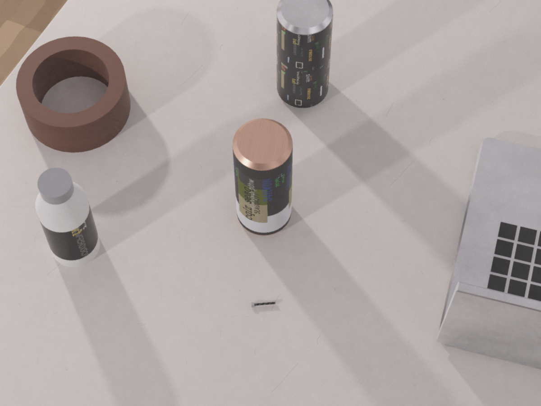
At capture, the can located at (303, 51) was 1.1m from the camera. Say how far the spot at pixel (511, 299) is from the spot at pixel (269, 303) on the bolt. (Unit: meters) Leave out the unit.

0.28

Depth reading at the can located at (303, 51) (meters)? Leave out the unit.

1.1

